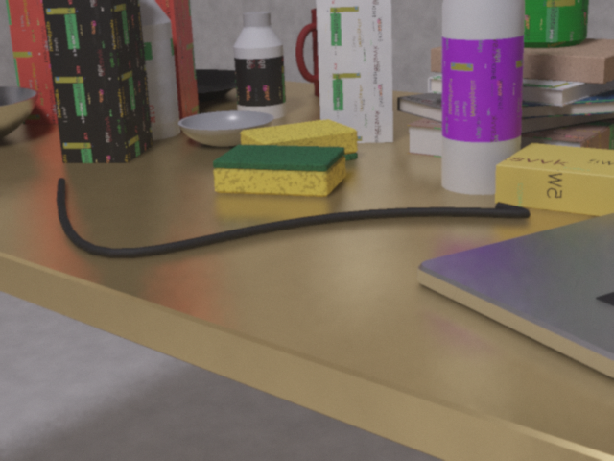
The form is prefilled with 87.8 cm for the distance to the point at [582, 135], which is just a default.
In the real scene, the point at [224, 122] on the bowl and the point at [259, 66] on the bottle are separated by 8.7 cm, point to point.
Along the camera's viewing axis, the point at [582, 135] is 74.9 cm out.
